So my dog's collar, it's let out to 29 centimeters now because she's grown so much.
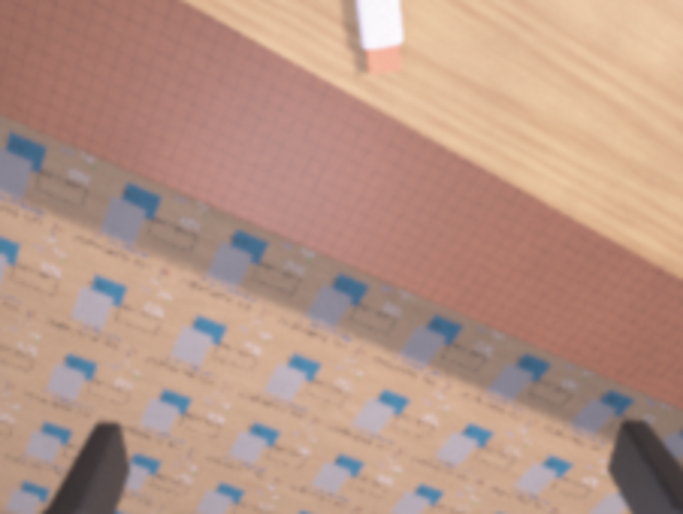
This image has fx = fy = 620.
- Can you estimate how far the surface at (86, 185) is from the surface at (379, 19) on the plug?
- 92.7 centimeters
